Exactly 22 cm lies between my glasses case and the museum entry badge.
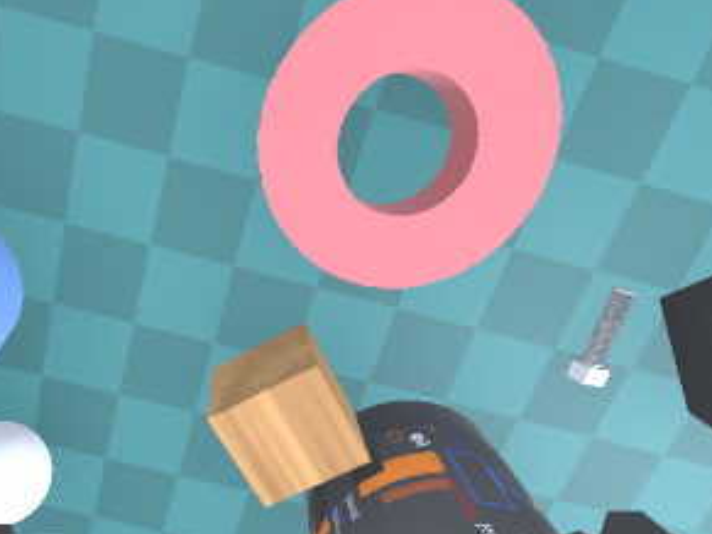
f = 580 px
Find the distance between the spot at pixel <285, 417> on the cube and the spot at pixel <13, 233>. 9.1 cm
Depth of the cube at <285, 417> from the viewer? 14.3 cm
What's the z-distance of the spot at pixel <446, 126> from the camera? 16.5 cm
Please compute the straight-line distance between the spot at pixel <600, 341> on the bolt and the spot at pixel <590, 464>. 4.6 cm
